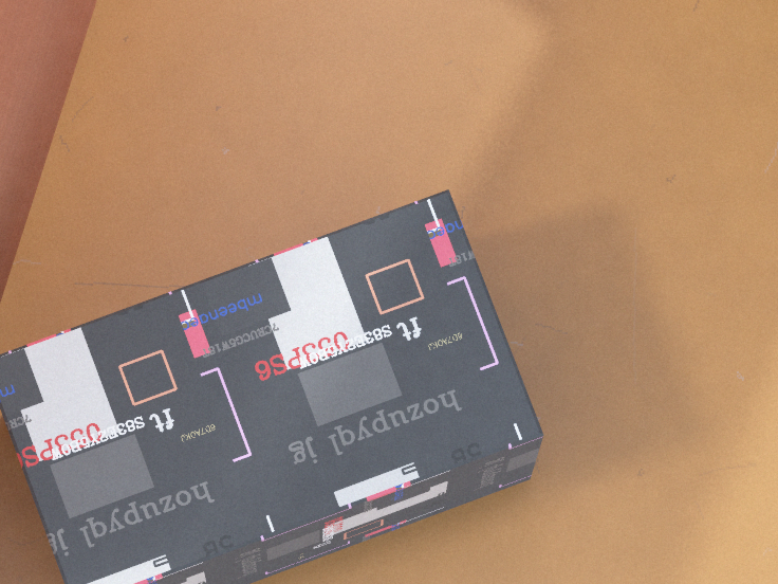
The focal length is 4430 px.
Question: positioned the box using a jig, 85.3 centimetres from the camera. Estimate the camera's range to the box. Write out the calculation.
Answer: Depth ≈ 85.3 cm (your figure)
No estimate is needed, so the answer is 85.3 cm.
